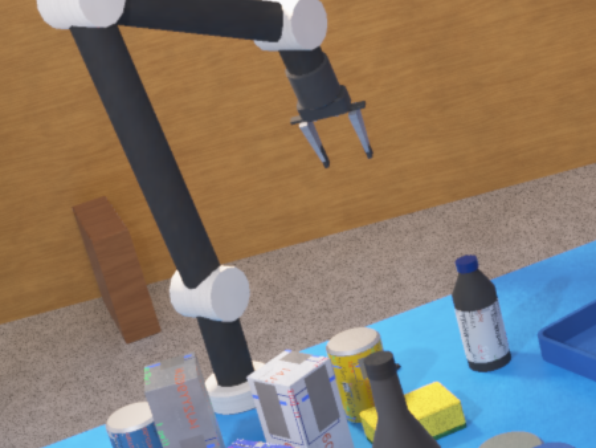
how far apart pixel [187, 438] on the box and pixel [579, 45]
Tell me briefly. ~326 cm
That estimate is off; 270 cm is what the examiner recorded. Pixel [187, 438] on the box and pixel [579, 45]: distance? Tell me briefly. According to the information above, 270 cm.
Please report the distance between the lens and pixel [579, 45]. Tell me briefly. The camera is 395 cm from pixel [579, 45].
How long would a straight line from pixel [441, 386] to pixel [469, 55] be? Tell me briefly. Straight line: 242 cm.
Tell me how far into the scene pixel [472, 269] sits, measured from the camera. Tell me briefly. It's 166 cm away.
